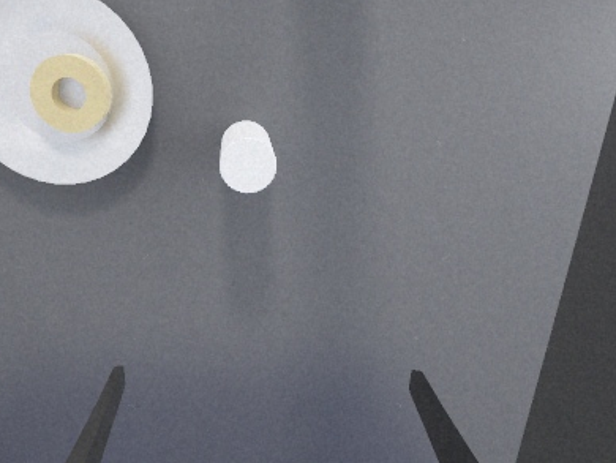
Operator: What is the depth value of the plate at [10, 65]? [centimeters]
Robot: 42.1 cm
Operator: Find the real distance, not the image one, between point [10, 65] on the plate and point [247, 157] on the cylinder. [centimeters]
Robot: 24.6 cm
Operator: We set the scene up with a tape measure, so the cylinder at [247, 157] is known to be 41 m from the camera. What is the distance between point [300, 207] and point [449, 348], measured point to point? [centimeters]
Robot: 26.2 cm
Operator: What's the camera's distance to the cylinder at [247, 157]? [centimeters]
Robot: 41 m can't be right. It looks like about 41.4 cm.
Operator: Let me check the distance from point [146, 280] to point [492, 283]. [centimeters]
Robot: 39.5 cm
